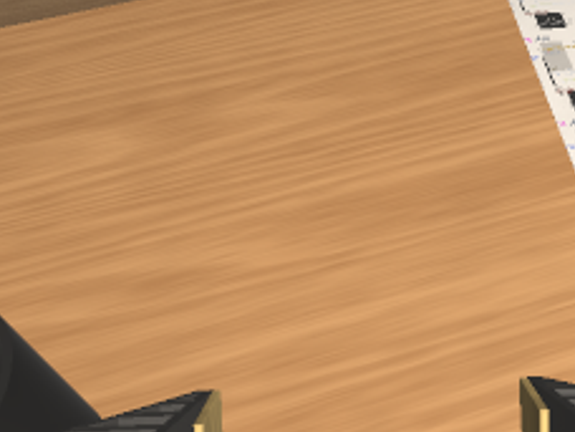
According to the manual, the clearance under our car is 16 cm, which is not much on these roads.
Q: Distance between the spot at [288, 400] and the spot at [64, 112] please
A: Around 23.2 cm
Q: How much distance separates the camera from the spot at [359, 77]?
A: Around 39.4 cm
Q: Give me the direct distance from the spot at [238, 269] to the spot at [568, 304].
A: Around 15.5 cm
